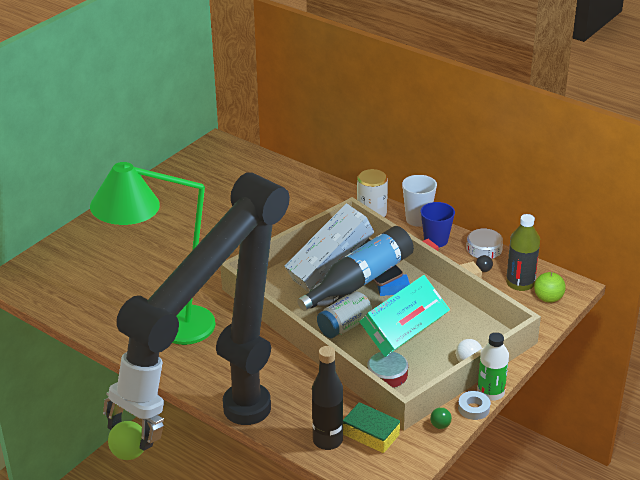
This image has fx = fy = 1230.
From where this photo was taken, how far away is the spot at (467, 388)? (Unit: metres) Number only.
2.54
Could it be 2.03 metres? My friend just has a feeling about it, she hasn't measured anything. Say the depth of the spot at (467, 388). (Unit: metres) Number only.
2.54
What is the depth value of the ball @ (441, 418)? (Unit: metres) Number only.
2.43
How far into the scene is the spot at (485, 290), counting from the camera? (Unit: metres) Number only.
2.7
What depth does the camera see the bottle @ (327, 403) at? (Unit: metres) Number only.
2.34
